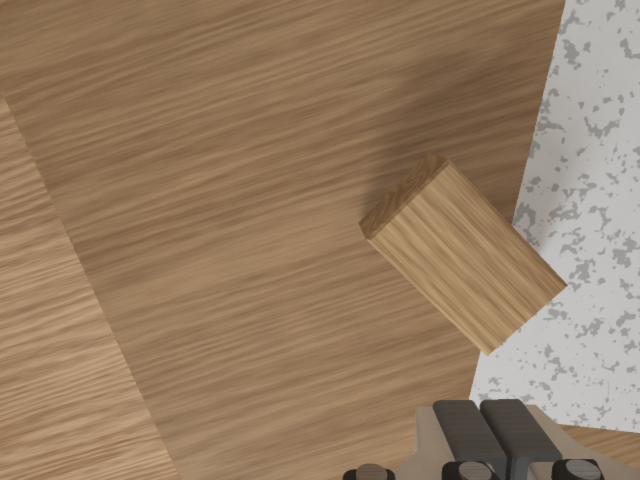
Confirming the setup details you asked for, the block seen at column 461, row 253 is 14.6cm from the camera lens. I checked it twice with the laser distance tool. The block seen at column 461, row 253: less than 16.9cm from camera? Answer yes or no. Yes.
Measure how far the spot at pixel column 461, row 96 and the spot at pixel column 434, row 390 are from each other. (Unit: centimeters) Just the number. 9.9
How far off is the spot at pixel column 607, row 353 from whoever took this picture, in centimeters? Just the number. 18.1
